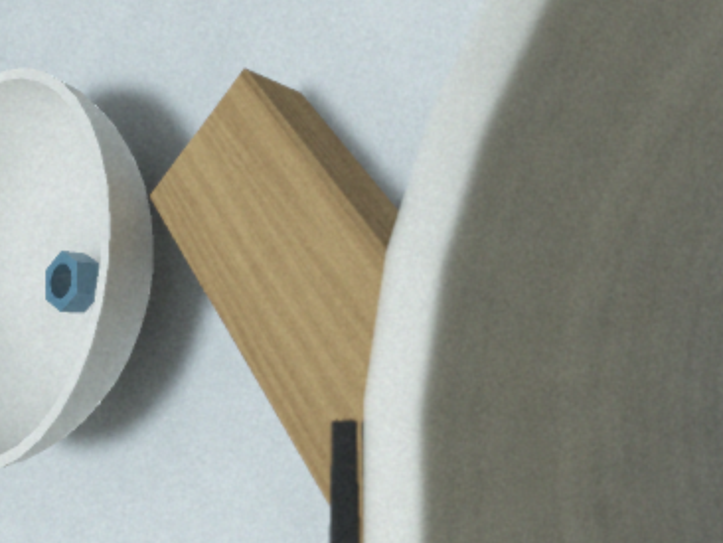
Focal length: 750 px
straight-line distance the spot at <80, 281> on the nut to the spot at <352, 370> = 10.8 centimeters.
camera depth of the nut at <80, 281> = 21.4 centimeters.
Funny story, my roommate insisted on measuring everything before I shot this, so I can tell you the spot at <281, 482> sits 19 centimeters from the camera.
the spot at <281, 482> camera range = 19 centimeters.
